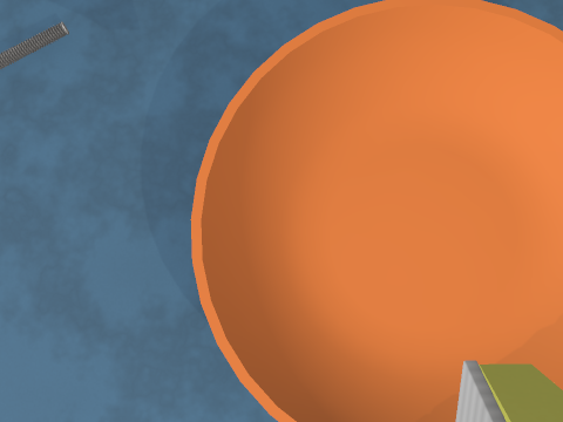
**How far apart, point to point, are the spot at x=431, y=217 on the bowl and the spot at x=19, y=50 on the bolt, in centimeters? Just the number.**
15

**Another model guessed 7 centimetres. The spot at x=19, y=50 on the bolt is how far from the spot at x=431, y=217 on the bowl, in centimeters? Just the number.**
15

